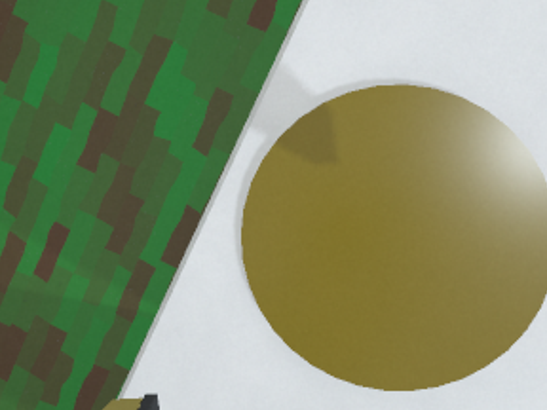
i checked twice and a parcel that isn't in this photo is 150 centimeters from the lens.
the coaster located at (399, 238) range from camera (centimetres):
18
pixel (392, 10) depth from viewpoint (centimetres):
17
